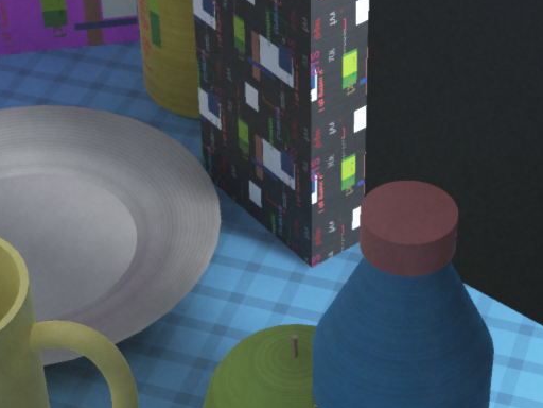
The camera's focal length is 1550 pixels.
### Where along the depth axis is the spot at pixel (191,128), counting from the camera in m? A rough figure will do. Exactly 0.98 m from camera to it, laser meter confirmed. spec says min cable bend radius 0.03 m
0.98 m

